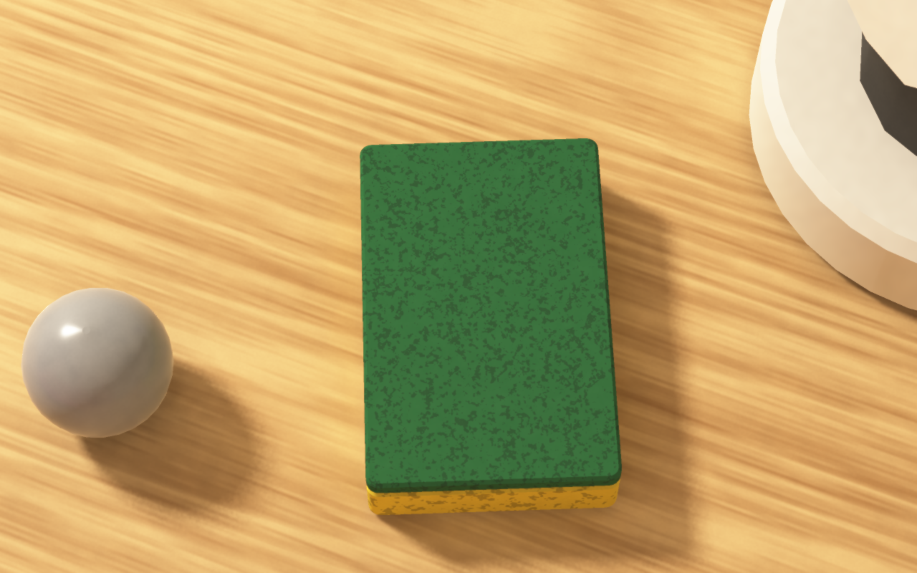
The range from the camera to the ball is 59.5 centimeters.
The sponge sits 61.7 centimeters from the camera.
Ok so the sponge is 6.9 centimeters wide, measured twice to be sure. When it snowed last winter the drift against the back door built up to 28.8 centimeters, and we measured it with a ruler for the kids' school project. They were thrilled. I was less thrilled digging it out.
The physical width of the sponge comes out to 6.9 centimeters.
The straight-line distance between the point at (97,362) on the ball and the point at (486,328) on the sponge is 10.7 centimeters.
